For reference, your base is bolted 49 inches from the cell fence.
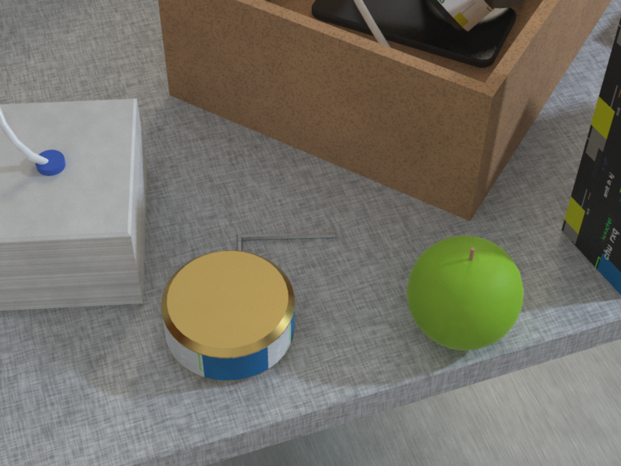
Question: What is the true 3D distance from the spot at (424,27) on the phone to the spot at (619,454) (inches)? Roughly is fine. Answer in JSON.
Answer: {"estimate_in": 37}

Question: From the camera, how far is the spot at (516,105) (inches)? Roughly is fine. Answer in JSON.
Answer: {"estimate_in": 31}

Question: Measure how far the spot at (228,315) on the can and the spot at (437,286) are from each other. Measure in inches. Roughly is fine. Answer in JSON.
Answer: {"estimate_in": 5}

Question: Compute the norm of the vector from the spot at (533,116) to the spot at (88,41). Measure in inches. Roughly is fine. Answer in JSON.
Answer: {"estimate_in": 14}

